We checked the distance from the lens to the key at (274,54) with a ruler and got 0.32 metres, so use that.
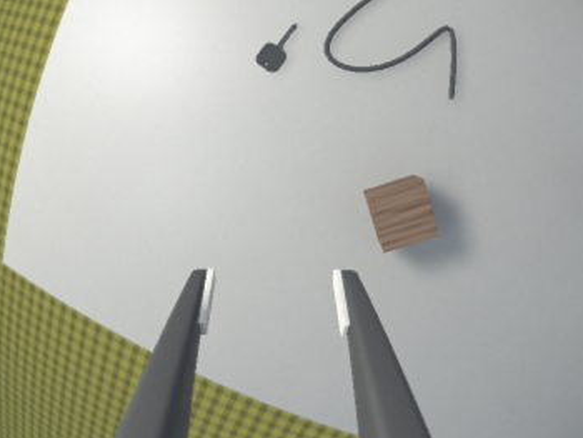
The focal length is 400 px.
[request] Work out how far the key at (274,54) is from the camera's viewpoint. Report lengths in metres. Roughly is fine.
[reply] Depth: 0.32 metres.
